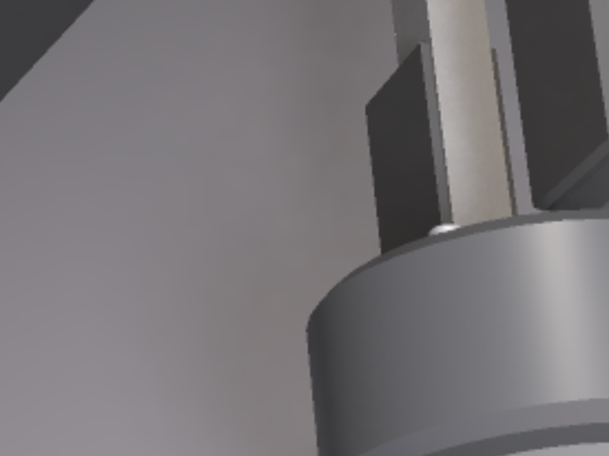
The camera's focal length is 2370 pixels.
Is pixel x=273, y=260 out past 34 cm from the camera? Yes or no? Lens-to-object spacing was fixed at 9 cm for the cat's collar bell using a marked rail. yes
